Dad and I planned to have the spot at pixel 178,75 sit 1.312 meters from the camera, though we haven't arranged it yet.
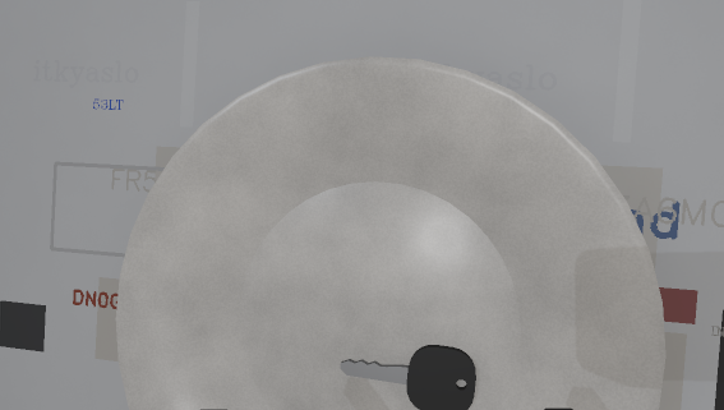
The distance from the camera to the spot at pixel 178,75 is 0.215 meters.
